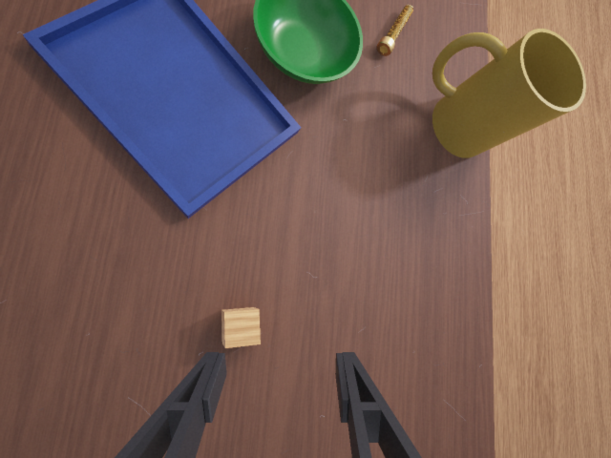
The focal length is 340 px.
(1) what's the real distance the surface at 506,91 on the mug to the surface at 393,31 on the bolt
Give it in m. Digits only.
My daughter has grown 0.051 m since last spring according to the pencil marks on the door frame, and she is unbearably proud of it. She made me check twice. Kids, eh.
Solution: 0.126
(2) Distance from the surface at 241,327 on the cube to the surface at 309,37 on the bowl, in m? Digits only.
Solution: 0.254
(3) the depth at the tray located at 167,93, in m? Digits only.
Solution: 0.257
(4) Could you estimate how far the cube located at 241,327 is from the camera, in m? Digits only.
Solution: 0.227
